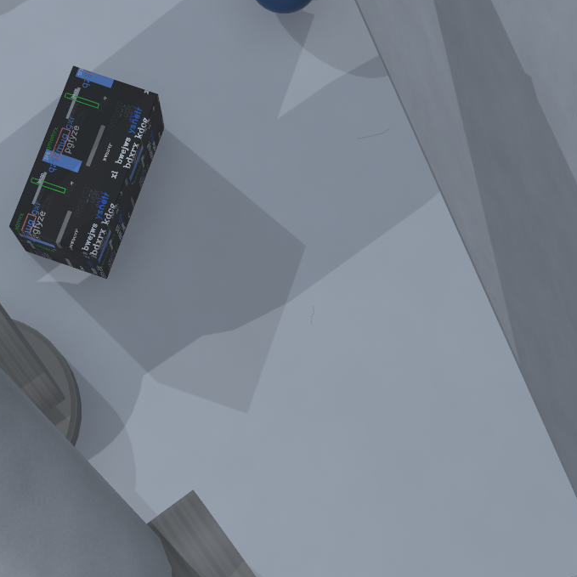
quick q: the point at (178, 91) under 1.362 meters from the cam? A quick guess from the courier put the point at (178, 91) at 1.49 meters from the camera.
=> yes
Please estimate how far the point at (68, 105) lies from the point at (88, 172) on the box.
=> 0.052 meters
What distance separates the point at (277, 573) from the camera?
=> 1.062 meters
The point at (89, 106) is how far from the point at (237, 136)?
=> 0.132 meters
